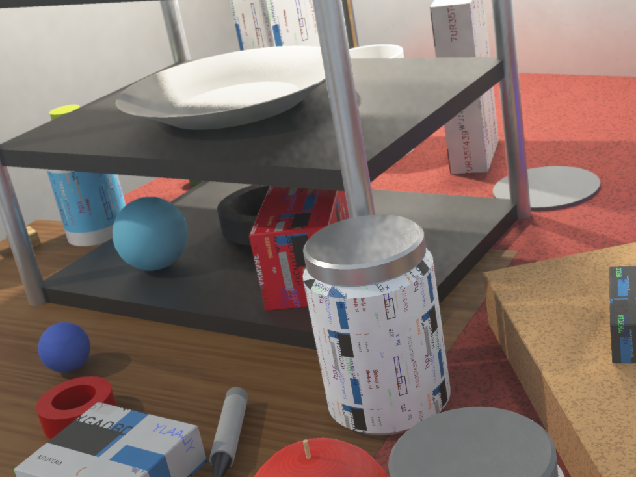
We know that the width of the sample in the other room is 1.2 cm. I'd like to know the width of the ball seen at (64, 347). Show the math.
Distance: about 77.1 cm
Edge pixels: (38, 347), (90, 347)
Size in the image = 90 - 38 = 52 px
Focal length: about 990 px
True size = distance * size in the image / focal length = 77.1 * 52 / 990 = 4.0 cm
